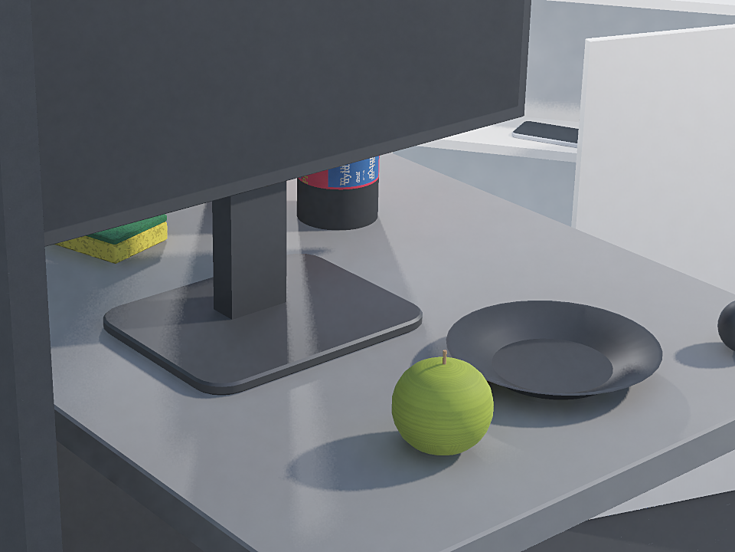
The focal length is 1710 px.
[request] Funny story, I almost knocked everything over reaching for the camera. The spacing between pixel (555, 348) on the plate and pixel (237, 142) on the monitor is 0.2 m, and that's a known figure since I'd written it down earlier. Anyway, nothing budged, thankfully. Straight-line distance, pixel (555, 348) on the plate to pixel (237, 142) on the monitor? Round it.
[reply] 0.2 m
